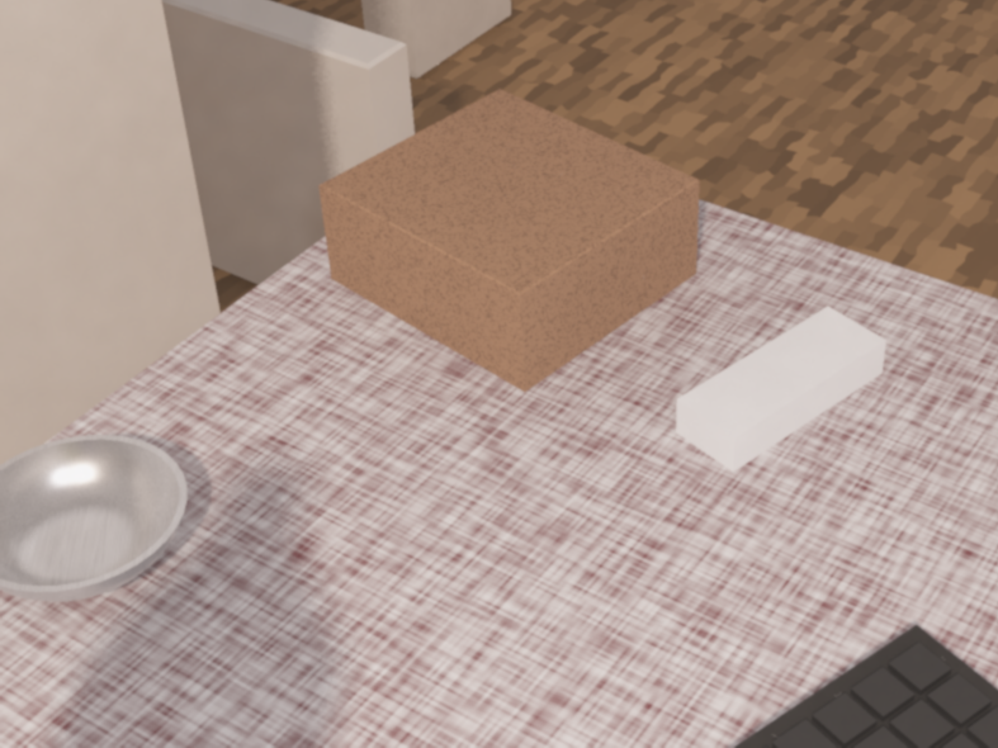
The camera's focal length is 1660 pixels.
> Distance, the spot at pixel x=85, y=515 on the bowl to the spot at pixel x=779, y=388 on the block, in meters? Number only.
0.296
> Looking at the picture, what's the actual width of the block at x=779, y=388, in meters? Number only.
0.039
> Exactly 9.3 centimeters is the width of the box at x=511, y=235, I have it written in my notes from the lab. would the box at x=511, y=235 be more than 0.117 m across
No.
